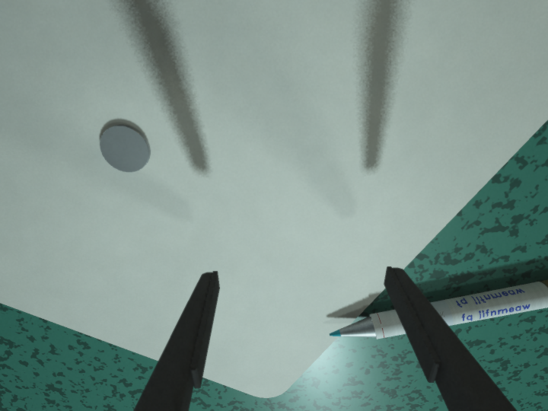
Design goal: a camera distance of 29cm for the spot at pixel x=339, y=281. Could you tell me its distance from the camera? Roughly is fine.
16cm
